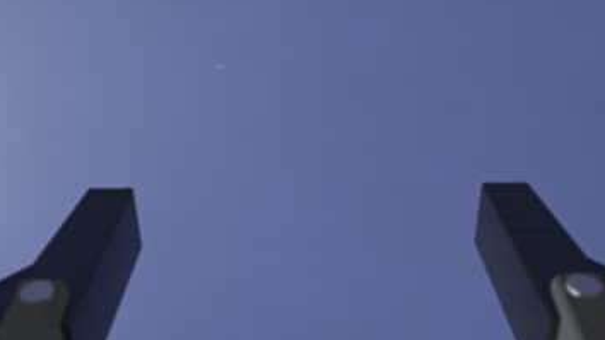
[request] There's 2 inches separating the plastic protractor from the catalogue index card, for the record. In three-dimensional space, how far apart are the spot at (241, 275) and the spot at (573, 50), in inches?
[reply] 6.1 inches.
